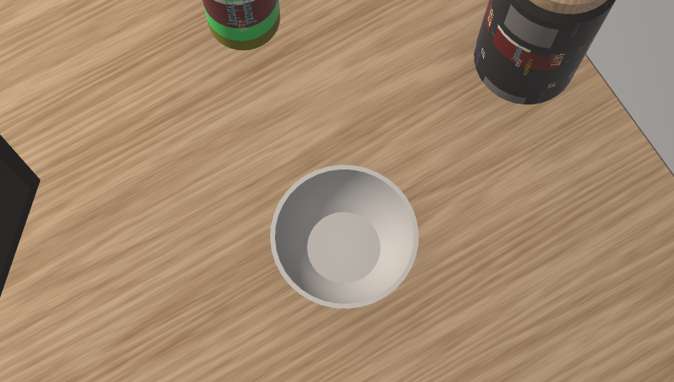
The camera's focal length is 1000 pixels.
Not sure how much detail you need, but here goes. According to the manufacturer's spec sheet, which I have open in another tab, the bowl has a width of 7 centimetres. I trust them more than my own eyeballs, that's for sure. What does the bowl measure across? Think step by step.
Actual span = 7.0 cm (as stated)
So the width is 7.0 cm.
